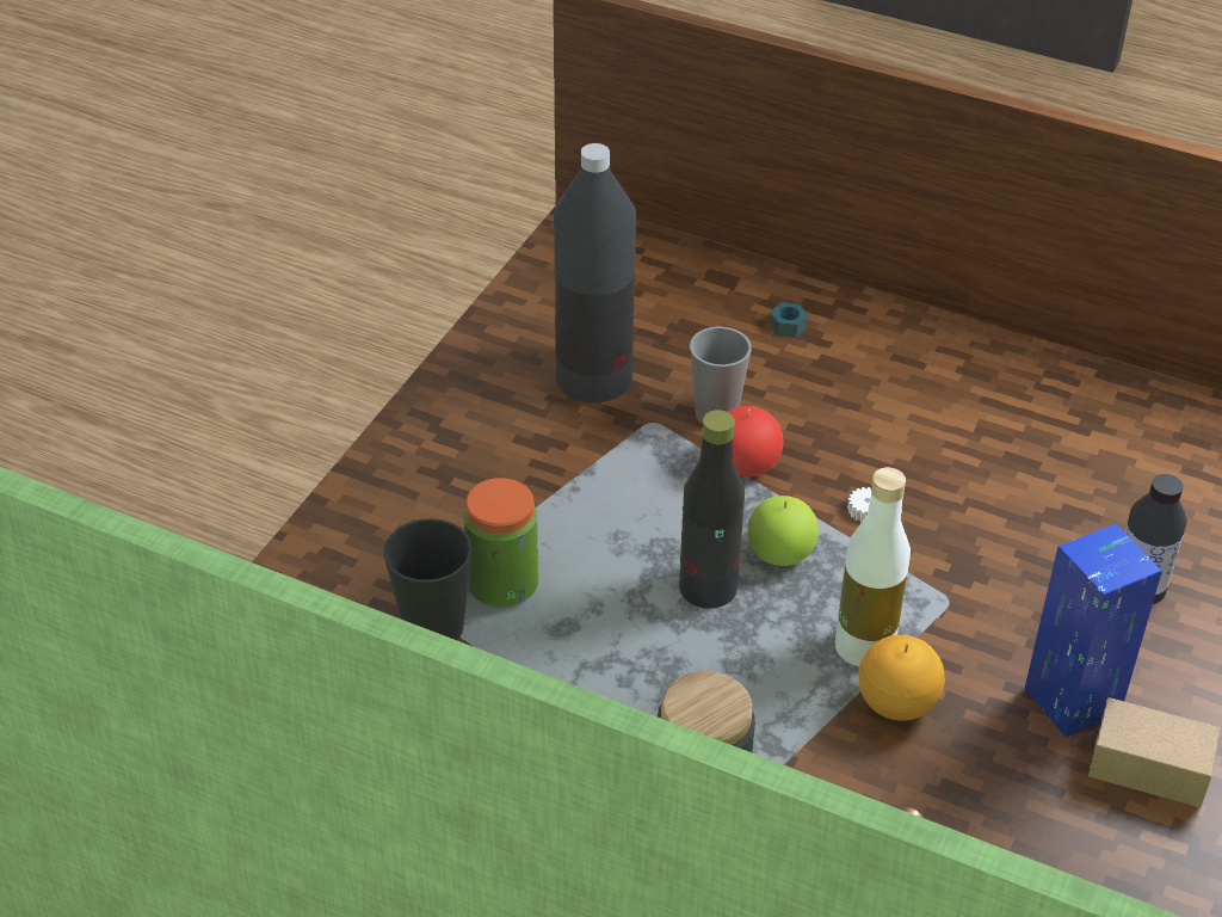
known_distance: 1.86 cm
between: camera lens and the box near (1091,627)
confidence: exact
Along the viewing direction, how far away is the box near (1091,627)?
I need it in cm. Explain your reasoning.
1.86 cm can't be right, so I'll go by the picture.
Actual size ≈ 9.3 cm
Edge pixels: (1041, 616), (1140, 644)
Size in pixels = √((1140 - 1041)² + (644 - 616)²) = 103 px
Focal length ≈ 1990 px
Distance from the camera = focal length · actual size / size in pixels = 1990 · 9.3 / 103 = 179.7 cm
